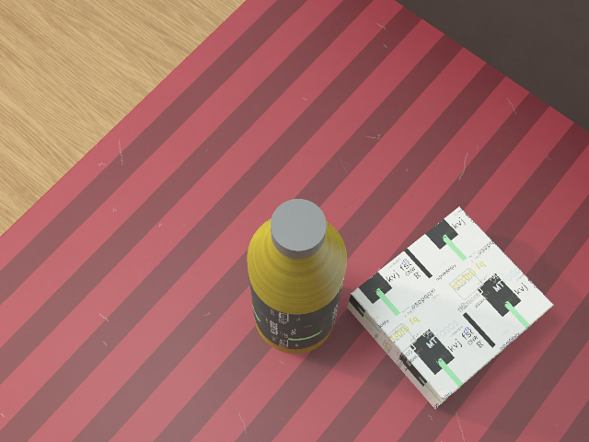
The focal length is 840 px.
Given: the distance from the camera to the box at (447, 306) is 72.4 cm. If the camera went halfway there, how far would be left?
36.2 cm
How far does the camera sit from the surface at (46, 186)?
Around 192.5 cm
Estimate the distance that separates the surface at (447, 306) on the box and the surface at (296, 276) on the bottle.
Around 19.1 cm
